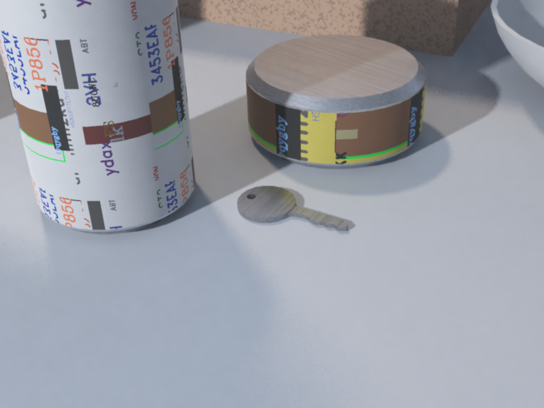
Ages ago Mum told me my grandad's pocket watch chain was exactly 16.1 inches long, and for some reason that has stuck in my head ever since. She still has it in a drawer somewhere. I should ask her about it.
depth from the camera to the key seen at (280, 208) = 11.8 inches
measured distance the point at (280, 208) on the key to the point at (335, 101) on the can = 2.1 inches
